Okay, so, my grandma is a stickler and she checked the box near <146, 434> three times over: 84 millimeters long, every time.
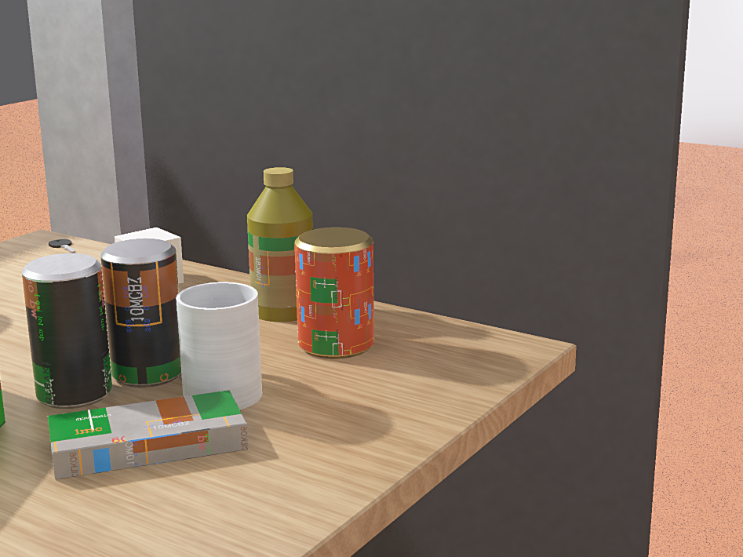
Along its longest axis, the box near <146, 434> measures 84 millimeters.
